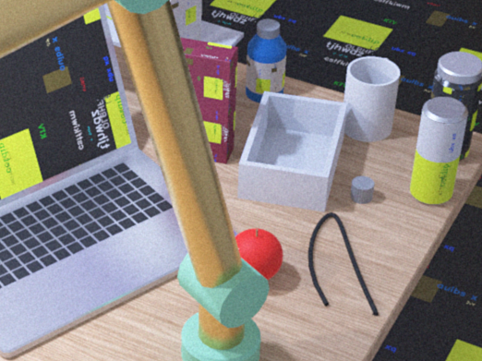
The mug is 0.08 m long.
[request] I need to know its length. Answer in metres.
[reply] 0.08
